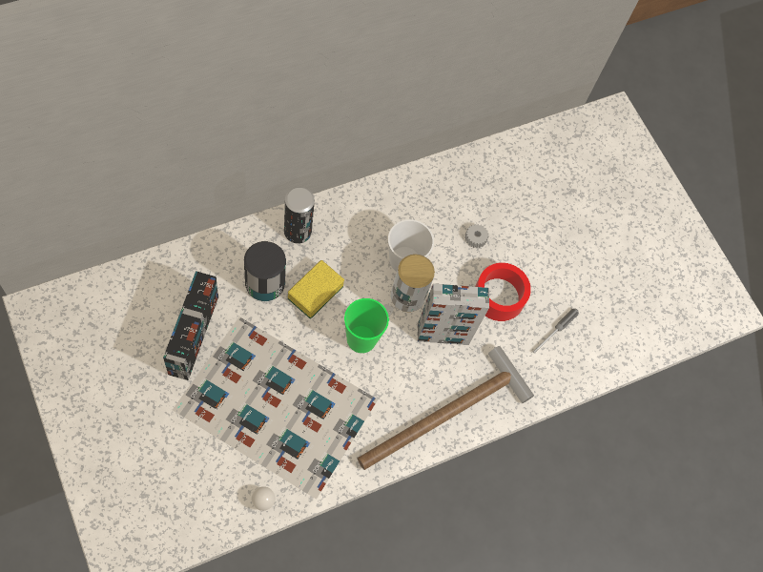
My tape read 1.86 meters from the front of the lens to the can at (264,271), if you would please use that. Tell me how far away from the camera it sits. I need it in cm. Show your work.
Distance from the camera = 186.0 cm (as stated)
No estimate is needed, so the answer is 186.0 cm.
